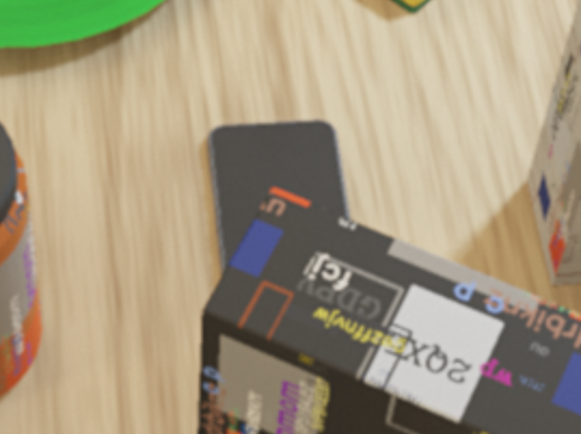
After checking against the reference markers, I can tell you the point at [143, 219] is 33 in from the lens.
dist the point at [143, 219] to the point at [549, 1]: 9 in
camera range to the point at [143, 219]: 33 in
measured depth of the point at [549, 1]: 36 in
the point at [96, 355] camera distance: 31 in
